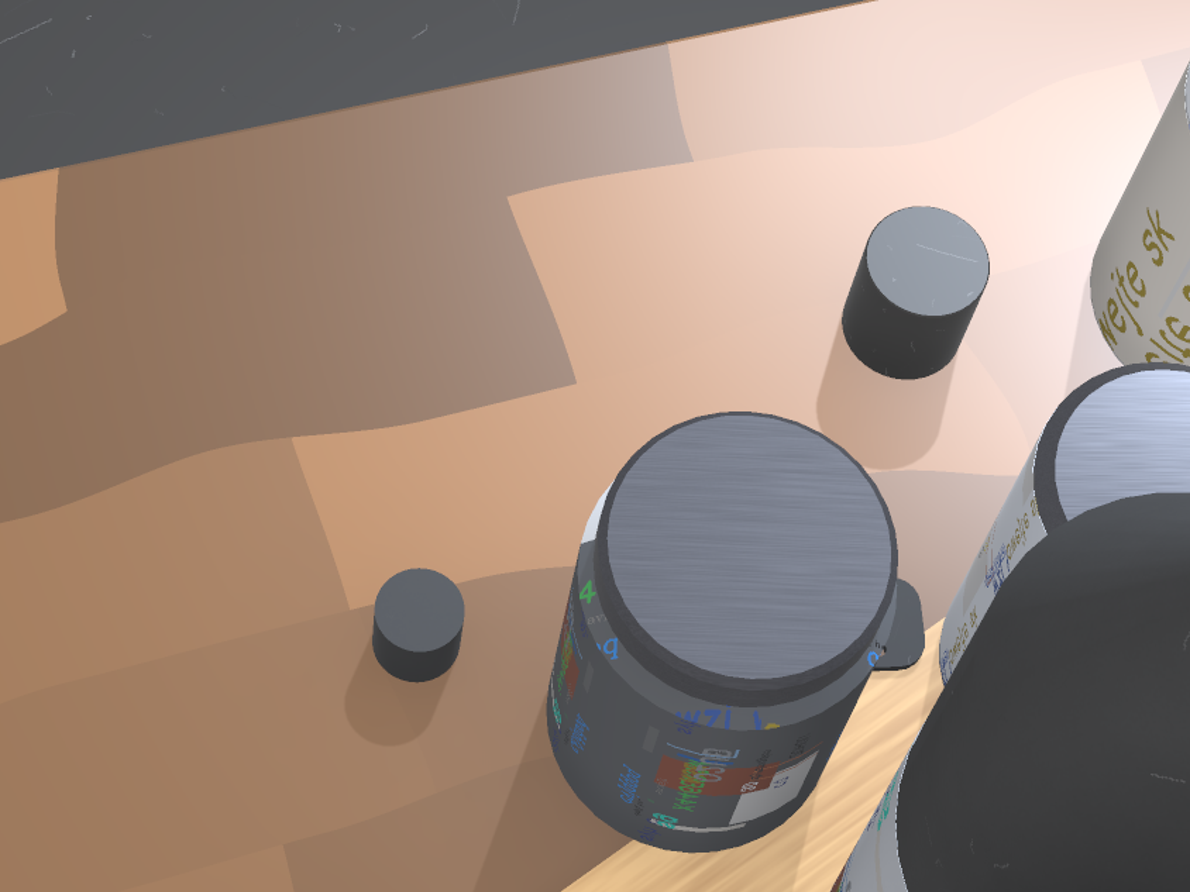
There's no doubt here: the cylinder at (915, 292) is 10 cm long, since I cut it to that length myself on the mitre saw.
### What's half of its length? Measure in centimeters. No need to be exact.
5

